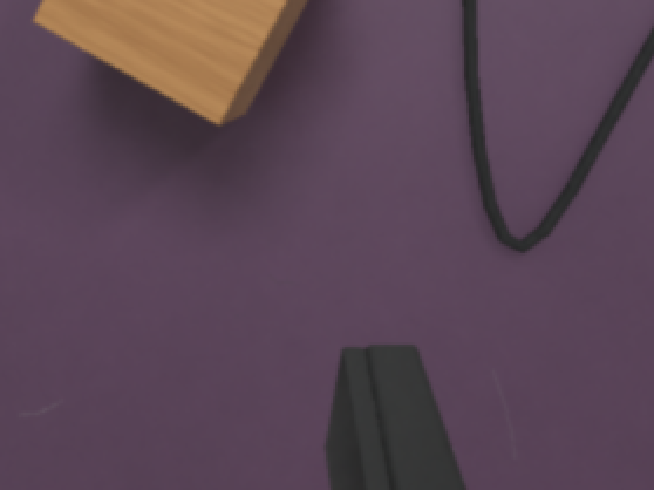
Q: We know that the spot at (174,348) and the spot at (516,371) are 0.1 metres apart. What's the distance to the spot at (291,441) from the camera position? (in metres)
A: 0.29
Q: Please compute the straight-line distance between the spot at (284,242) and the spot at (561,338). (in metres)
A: 0.082
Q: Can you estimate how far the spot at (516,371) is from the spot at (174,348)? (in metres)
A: 0.1
